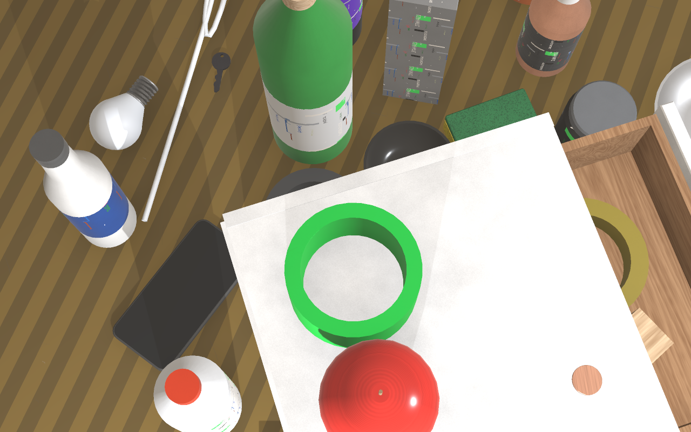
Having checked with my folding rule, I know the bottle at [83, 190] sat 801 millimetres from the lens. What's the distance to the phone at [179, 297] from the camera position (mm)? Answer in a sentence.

The camera sees the phone at [179, 297] at a depth of 907 millimetres.

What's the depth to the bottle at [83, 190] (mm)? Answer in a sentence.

The z-distance from the camera to the bottle at [83, 190] is 801 millimetres.

